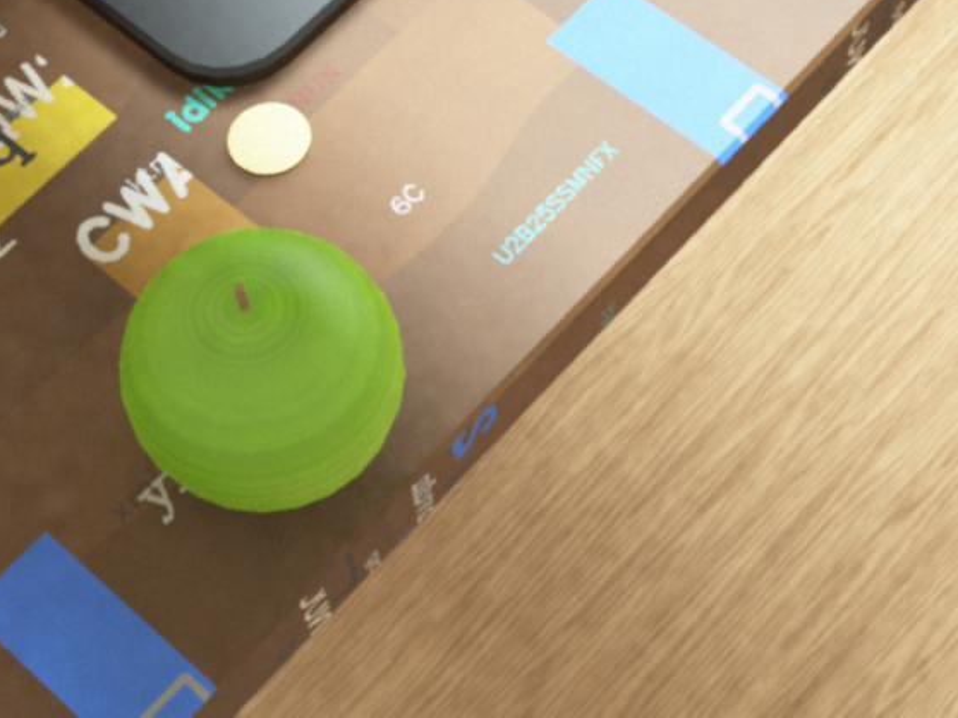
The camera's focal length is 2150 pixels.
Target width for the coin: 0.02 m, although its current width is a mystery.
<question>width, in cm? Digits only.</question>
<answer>2.4</answer>
